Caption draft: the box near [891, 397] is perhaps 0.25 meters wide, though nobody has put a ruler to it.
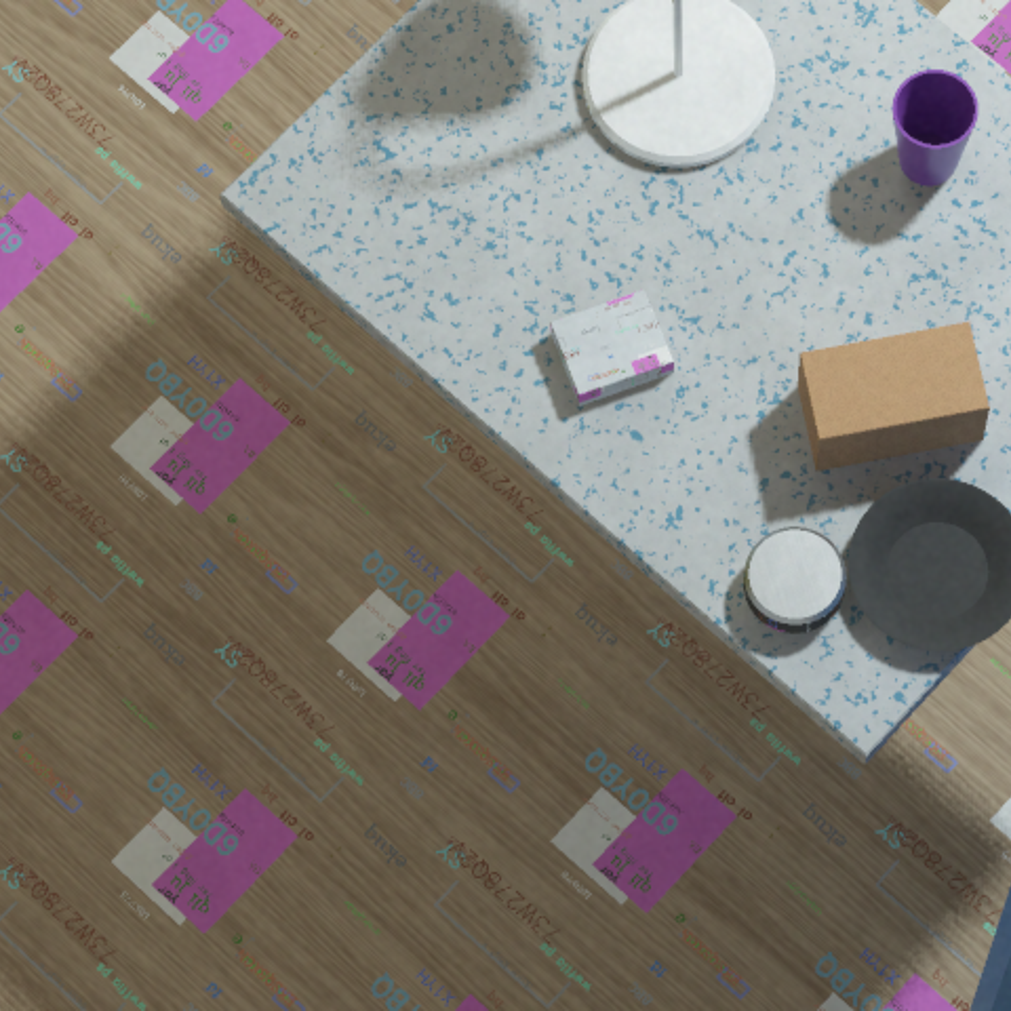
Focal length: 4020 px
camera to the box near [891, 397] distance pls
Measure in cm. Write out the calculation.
Real size ≈ 10.2 cm
Opposite edges: (882, 337), (904, 453)
Size in the image = √((904 - 882)² + (453 - 337)²) = 118 px
Distance = focal length · real size / size in the image = 4020 · 10.2 / 118 = 347.5 cm
